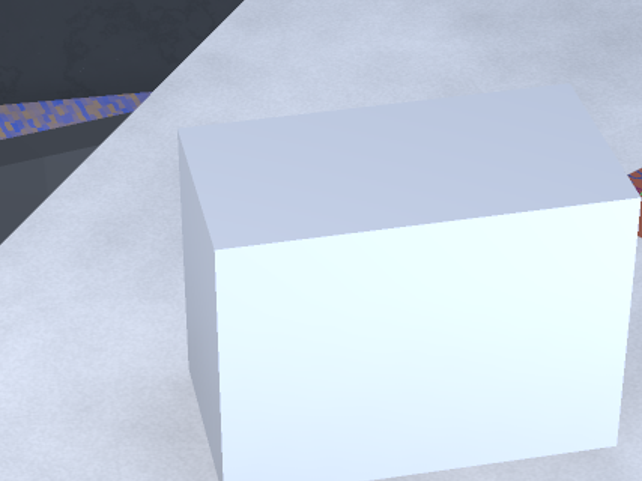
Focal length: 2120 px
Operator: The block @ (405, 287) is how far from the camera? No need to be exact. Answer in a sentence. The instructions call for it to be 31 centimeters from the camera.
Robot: The depth is 35 centimeters.
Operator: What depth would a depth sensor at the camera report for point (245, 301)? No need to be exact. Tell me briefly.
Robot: Somewhere near 34 centimeters.
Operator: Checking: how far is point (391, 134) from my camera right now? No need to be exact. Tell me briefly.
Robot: About 37 centimeters from the camera.
